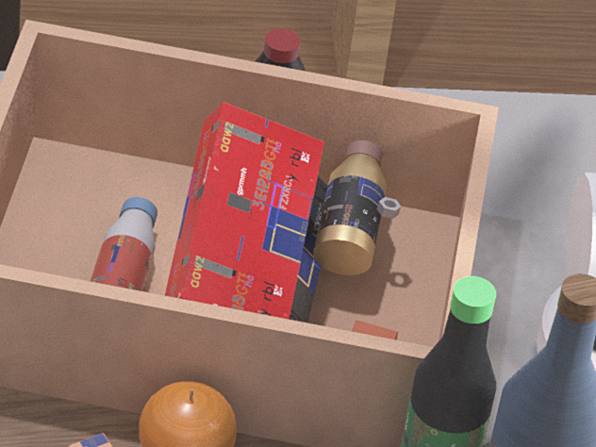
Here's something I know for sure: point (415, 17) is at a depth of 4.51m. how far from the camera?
4.51m
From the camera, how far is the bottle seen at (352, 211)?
2.51m
